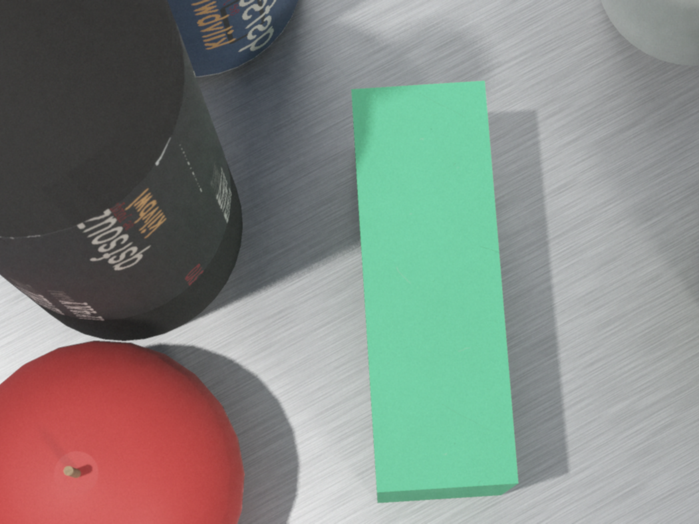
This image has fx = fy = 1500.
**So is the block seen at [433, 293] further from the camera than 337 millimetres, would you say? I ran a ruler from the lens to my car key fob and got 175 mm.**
yes

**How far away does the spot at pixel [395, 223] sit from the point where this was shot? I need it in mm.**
431

